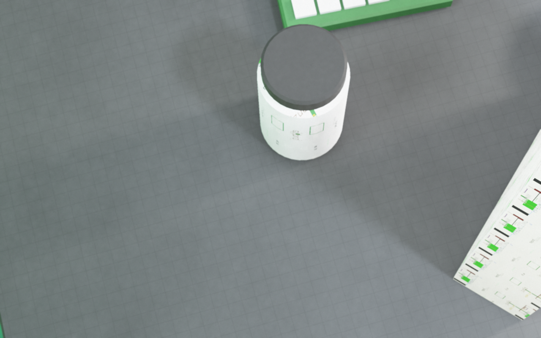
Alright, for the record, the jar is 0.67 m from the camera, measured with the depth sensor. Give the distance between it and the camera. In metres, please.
0.67 m
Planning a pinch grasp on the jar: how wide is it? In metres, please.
0.058 m
